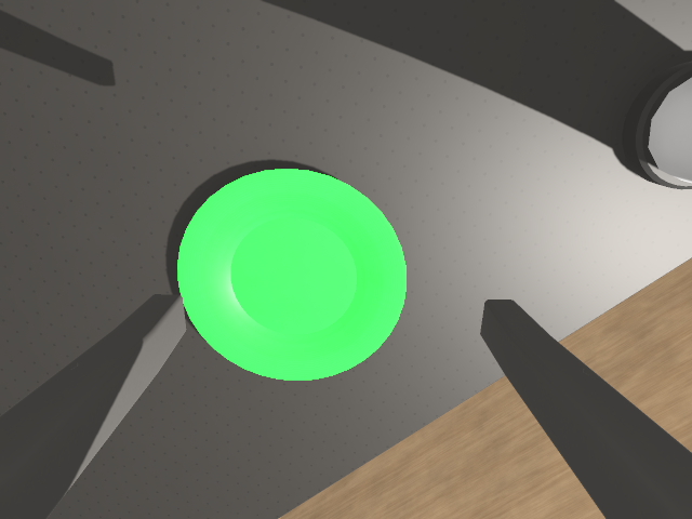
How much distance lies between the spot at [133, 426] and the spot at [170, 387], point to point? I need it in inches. Straight line: 2.5 inches.
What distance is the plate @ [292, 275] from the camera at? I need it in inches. Depth: 14.7 inches.
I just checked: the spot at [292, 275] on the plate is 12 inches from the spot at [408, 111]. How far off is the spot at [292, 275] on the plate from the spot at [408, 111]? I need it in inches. Straight line: 12 inches.
